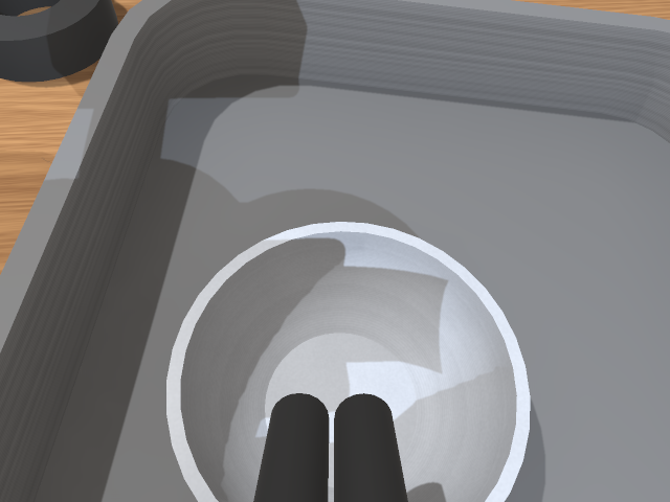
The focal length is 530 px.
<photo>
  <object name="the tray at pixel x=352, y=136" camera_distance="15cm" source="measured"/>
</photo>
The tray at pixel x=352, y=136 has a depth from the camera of 15cm.
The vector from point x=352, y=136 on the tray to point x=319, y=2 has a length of 3.6cm.
